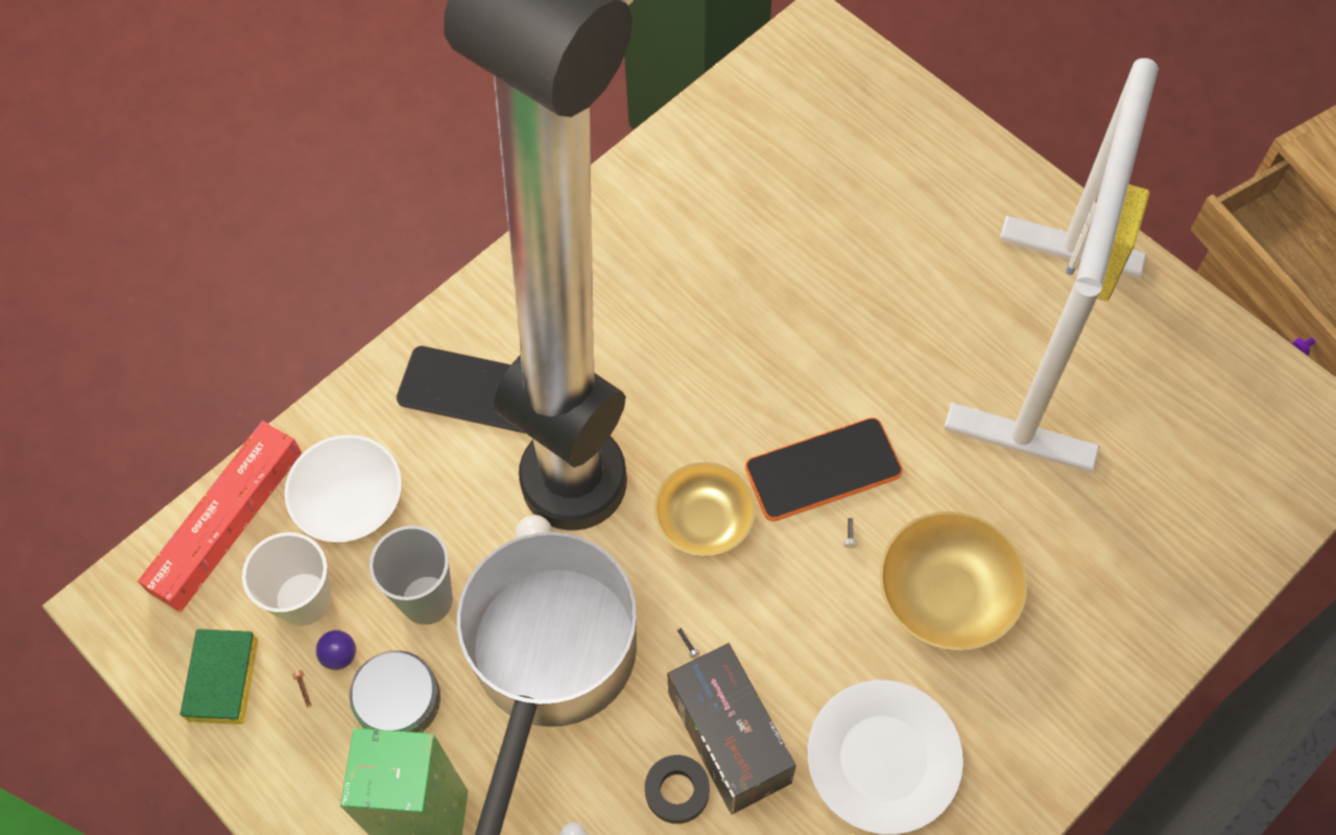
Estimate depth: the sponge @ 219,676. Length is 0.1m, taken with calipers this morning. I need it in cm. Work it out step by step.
True size ~ 10.0 cm (your figure)
Edges: (211, 722), (227, 631)
Size in pixels = sqrt((227 - 211)**2 + (722 - 631)**2) = 92 px
Focal length ~ 1550 px
Distance from the camera = focal length * true size / size in pixels = 1550 * 10.0 / 92 = 168.5 cm
